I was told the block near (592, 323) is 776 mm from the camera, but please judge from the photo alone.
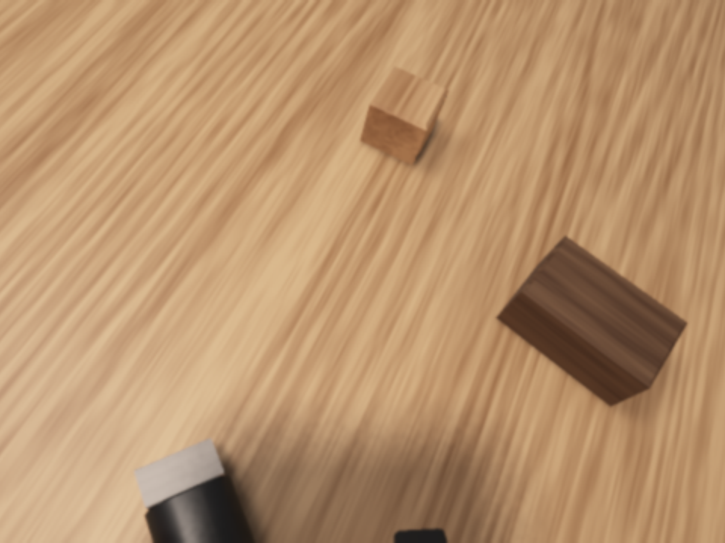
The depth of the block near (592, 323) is 173 mm.
